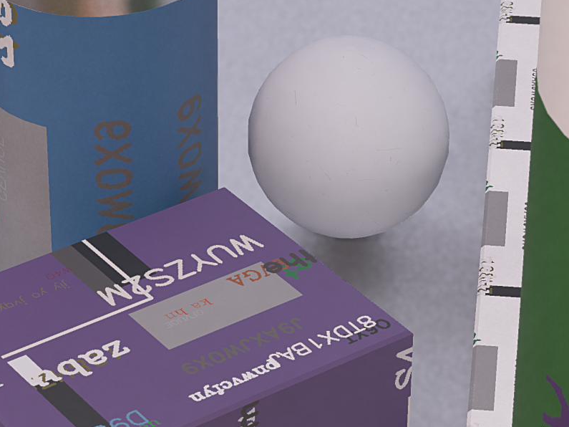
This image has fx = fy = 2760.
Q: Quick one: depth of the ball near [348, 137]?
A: 63.2 centimeters
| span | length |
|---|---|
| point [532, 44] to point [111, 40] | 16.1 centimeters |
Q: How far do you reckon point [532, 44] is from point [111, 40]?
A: 16.1 centimeters
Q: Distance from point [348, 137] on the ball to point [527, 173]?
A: 4.4 centimeters
